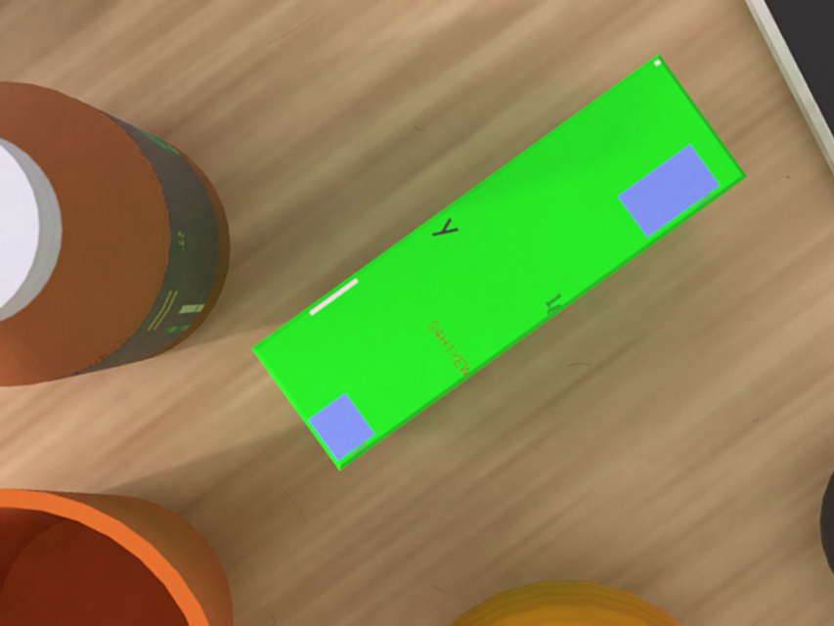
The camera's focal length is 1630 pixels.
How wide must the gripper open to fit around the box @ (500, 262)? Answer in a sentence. I'd say 2.5 centimetres.
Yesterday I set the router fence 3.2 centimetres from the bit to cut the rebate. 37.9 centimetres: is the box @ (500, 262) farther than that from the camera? no
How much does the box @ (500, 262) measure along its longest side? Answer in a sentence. It comes to about 8.5 centimetres.
